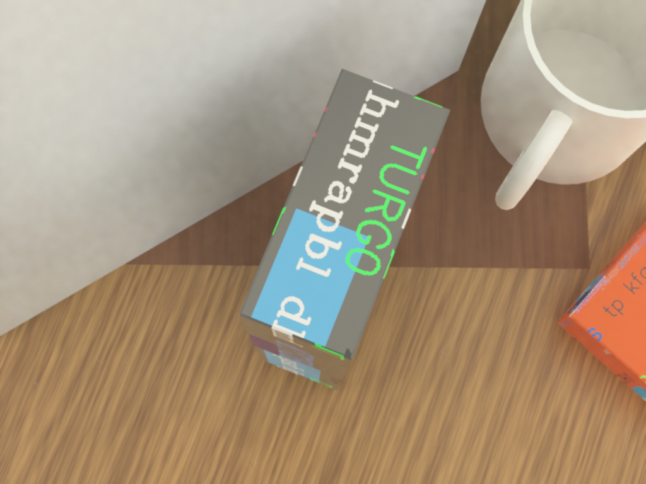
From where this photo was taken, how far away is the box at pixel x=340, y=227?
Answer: Approximately 33.9 centimetres
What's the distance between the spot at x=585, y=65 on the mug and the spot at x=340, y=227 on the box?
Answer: Approximately 24.2 centimetres
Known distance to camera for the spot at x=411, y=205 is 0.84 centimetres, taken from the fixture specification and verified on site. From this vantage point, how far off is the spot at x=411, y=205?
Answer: Roughly 34.1 centimetres. The 0.84 centimetres figure must have the wrong number or unit.
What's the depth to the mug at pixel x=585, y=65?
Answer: Approximately 52.7 centimetres
